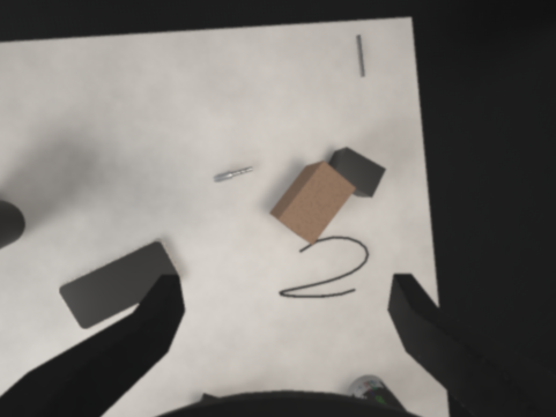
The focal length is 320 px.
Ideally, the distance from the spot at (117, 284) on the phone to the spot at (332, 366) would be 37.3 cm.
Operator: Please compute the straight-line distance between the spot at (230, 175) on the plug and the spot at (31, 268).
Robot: About 27.6 cm.
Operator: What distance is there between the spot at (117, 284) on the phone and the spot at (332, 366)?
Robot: About 33 cm.
